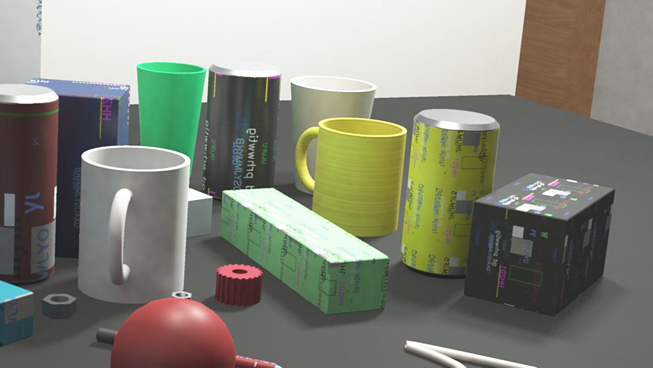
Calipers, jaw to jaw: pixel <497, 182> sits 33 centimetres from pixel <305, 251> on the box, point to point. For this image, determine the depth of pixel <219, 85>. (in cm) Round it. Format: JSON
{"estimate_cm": 78}

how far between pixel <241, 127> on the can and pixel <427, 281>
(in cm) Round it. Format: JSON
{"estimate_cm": 18}

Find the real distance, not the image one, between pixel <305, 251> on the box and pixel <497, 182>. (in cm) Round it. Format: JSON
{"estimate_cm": 33}

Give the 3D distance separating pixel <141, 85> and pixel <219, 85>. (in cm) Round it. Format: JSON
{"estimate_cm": 8}

